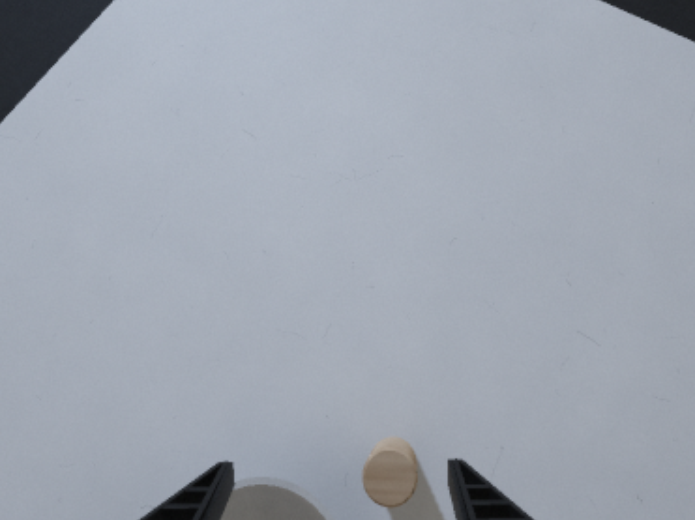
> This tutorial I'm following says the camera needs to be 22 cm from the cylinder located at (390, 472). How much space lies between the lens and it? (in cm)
The camera sees the cylinder located at (390, 472) at a depth of 19 cm.
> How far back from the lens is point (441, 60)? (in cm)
The camera depth at point (441, 60) is 28 cm.
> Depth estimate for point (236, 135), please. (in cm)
The camera sees point (236, 135) at a depth of 28 cm.
